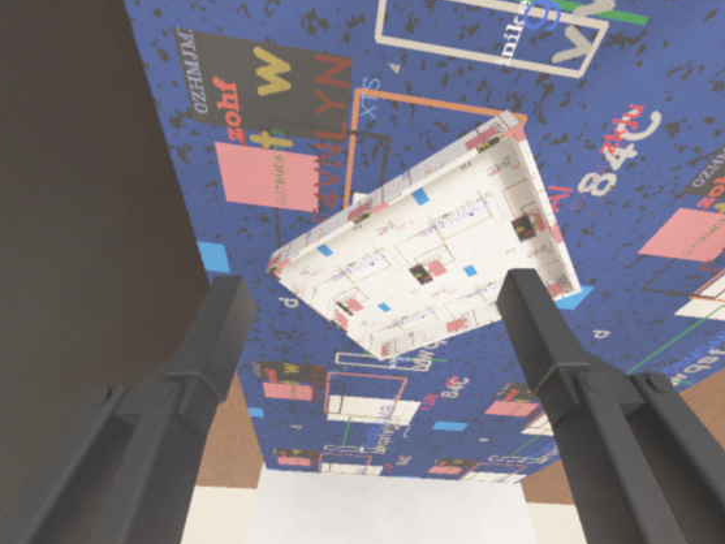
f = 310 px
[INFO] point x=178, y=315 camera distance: 880 mm
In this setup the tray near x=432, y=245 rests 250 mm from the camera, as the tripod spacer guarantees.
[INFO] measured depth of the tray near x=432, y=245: 250 mm
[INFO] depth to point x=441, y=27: 152 mm
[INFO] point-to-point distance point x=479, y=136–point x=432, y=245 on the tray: 94 mm
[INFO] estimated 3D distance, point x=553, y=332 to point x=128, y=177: 752 mm
